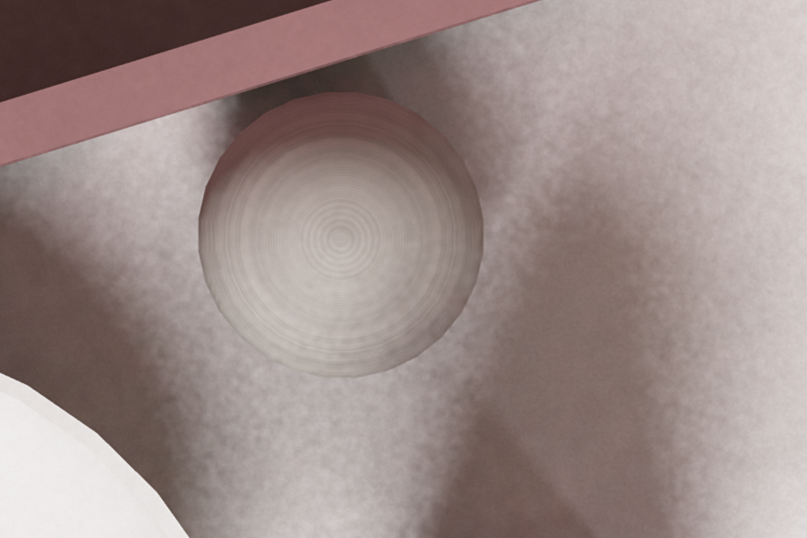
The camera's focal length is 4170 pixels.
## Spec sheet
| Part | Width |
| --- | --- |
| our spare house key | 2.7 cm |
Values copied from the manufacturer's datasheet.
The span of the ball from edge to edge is 5.2 cm.
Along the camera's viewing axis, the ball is 74.6 cm out.
